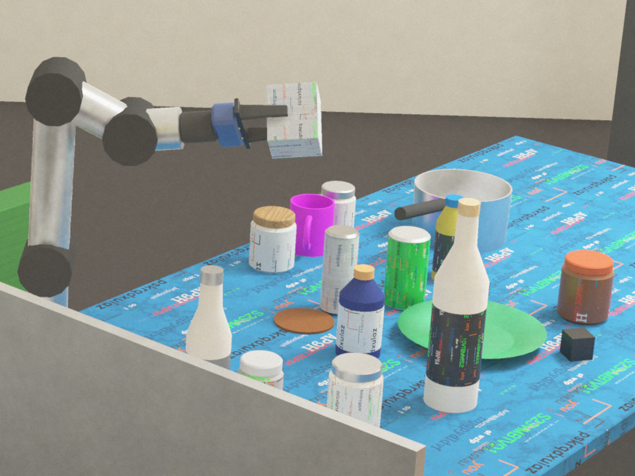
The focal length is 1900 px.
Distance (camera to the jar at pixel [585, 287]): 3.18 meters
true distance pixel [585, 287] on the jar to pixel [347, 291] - 0.44 meters
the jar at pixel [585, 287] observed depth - 3.18 meters
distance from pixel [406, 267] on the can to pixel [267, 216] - 0.28 meters
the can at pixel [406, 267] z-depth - 3.18 meters
